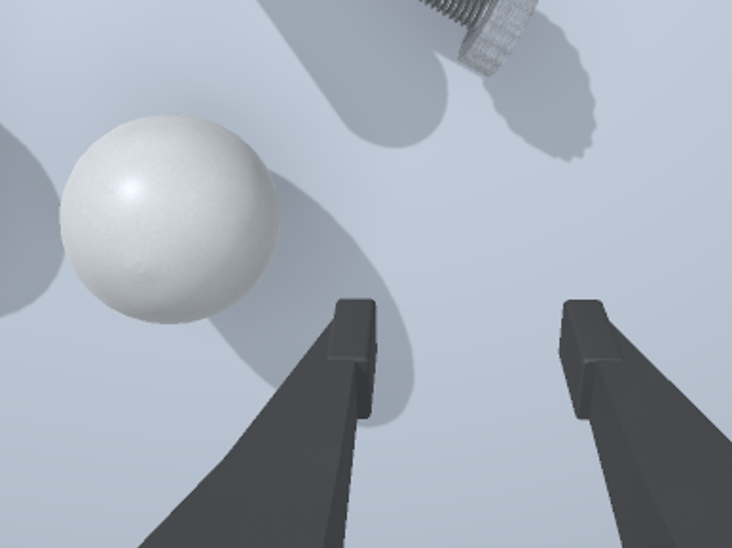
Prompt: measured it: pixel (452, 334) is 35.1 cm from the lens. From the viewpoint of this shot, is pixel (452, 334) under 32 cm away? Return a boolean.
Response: false

